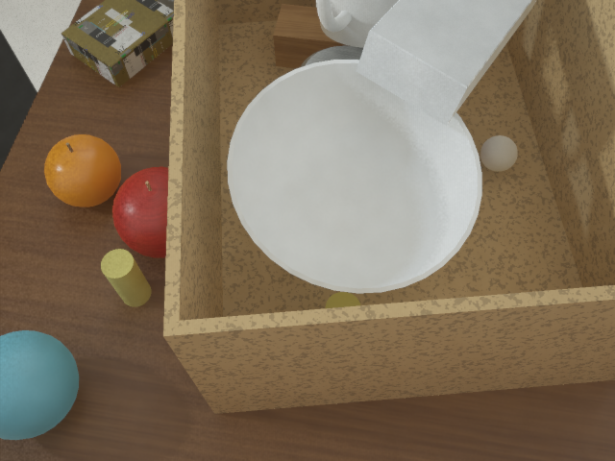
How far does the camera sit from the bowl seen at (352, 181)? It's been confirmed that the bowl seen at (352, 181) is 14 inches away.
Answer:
14 inches
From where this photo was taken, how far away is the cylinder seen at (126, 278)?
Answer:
14.8 inches
